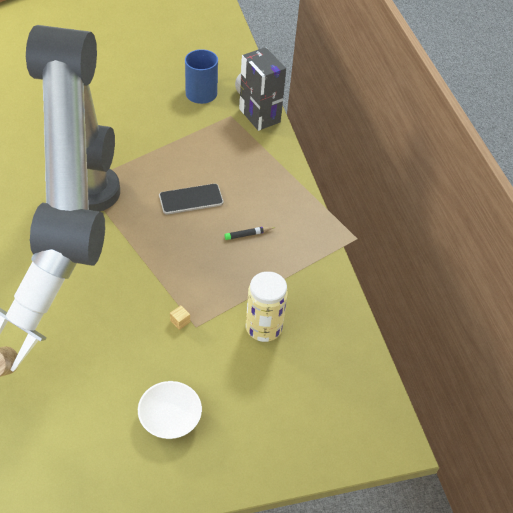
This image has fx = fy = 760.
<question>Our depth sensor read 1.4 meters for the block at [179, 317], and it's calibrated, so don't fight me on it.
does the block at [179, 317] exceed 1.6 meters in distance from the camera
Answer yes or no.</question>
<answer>no</answer>
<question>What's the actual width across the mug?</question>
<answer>Width-wise, the mug comes in at 0.07 meters.</answer>
